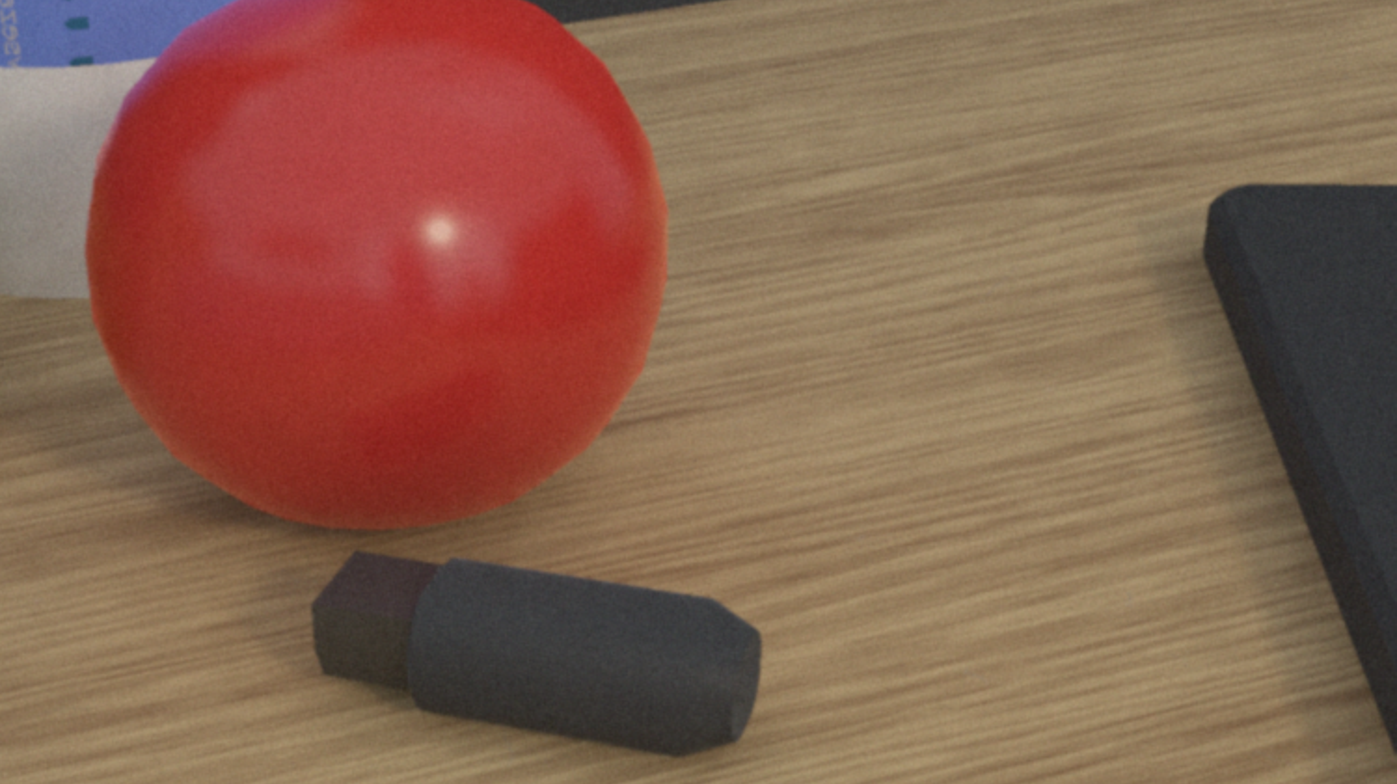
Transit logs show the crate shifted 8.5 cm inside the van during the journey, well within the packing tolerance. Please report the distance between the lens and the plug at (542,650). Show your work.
Physical span ≈ 5.4 cm
Opposite edges: (312, 614), (756, 688)
Span in the image = √((756 − 312)² + (688 − 614)²) = 450 px
Focal length ≈ 2380 px
Depth = focal length × physical span / span in the image = 2380 × 5.4 / 450 = 28.6 cm
